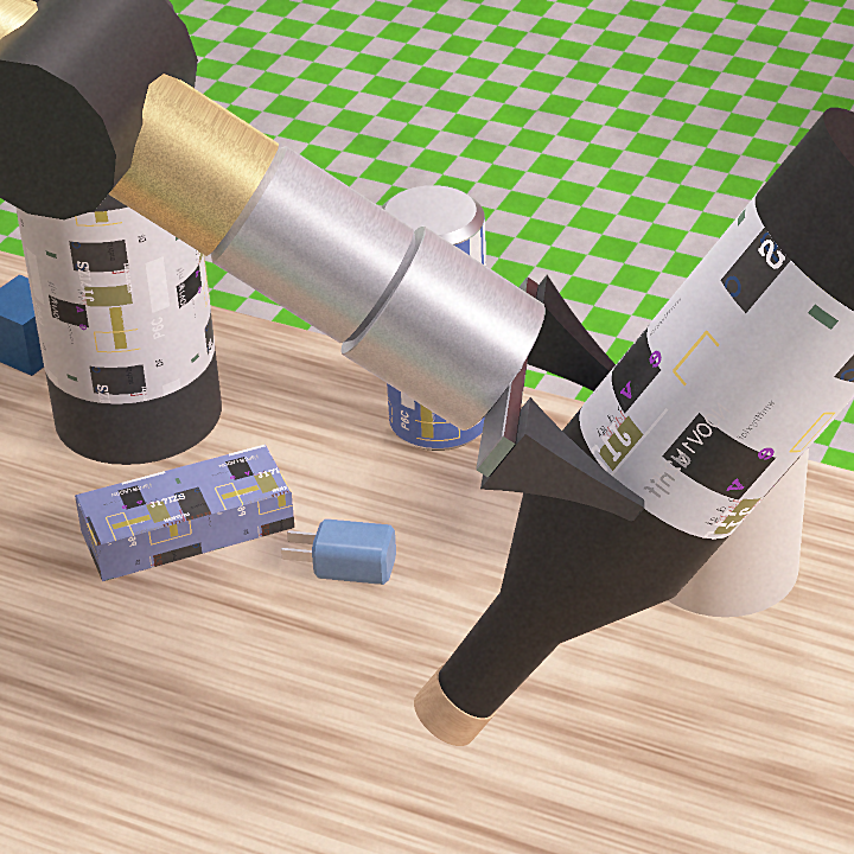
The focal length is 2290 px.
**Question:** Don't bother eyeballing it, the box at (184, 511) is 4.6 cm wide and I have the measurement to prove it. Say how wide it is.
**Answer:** 4.6 cm.

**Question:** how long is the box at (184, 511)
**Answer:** 10.1 cm.

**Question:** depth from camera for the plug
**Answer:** 109.8 cm.

